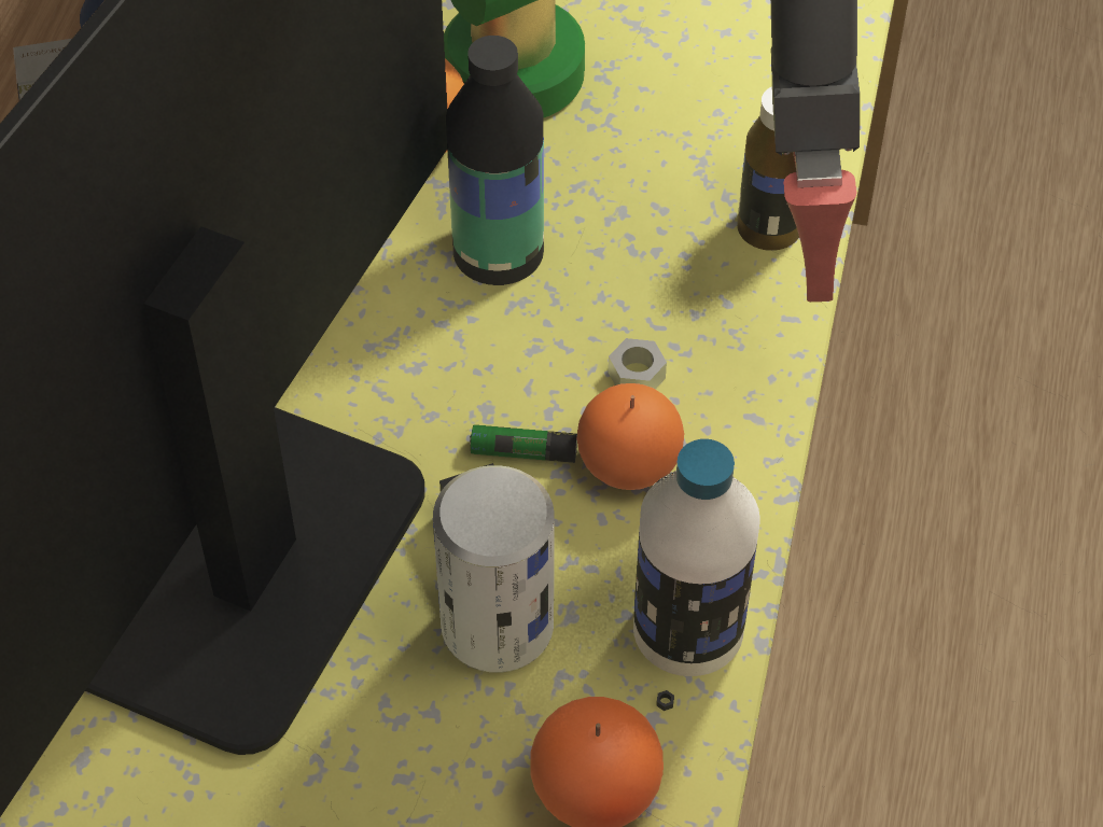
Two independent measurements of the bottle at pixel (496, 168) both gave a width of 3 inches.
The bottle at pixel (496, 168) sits 66.5 inches from the camera.
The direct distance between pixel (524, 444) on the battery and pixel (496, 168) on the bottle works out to 8.7 inches.
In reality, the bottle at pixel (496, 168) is 3 inches wide.
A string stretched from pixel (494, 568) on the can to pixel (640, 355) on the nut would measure 13.6 inches.
